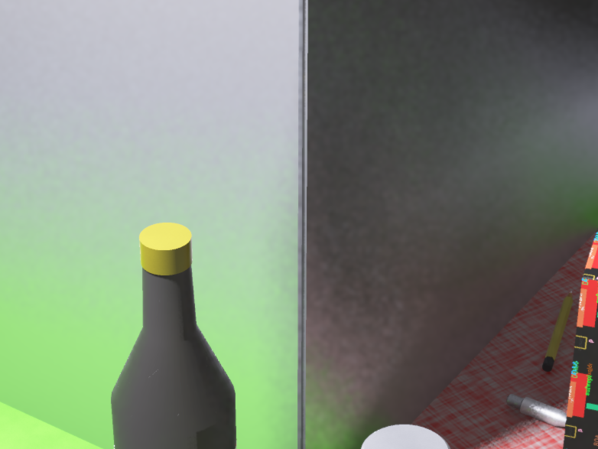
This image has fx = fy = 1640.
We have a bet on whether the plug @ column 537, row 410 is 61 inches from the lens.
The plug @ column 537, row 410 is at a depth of 49.9 inches.
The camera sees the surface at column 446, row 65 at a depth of 44.6 inches.
